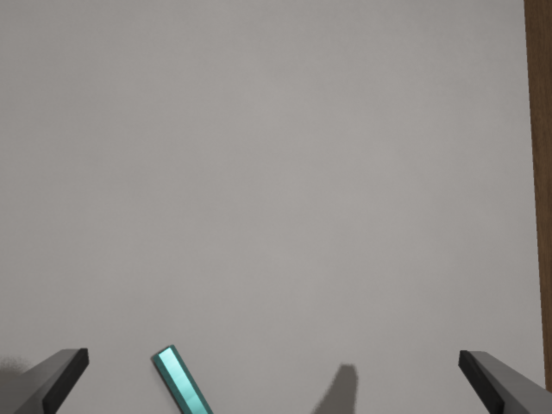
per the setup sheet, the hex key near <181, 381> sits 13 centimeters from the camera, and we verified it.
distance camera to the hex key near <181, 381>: 13 centimeters
